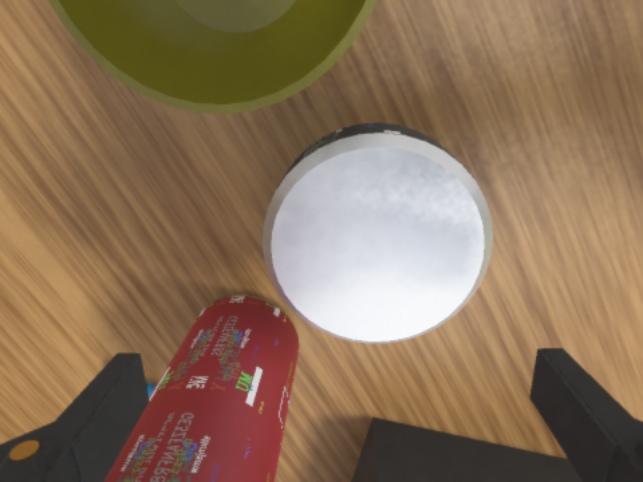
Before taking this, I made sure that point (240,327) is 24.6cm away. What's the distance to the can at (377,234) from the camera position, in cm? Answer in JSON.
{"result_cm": 21.3}
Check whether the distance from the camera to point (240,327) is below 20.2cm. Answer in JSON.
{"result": false}
